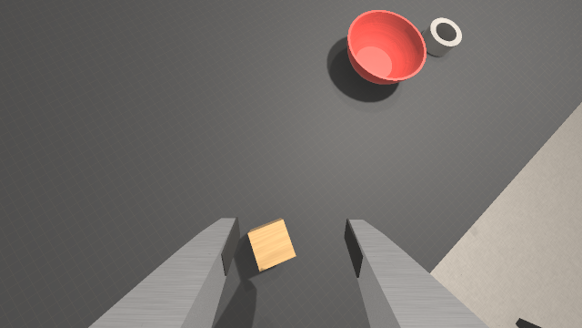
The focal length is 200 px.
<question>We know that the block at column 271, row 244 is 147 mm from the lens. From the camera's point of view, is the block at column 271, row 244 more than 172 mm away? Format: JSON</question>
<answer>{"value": false}</answer>
